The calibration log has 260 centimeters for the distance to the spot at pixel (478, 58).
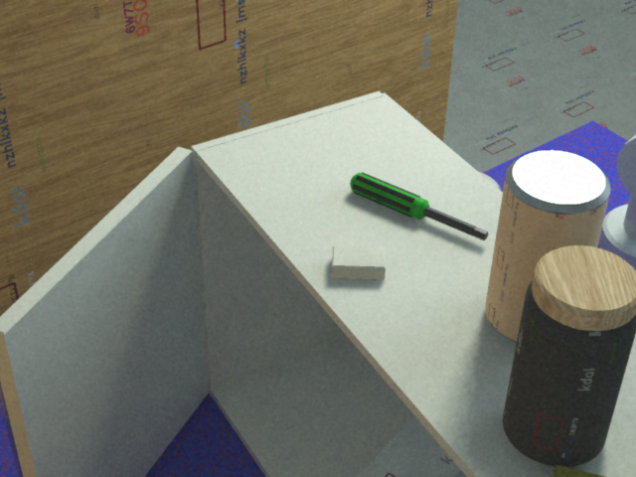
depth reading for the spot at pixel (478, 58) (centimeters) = 260
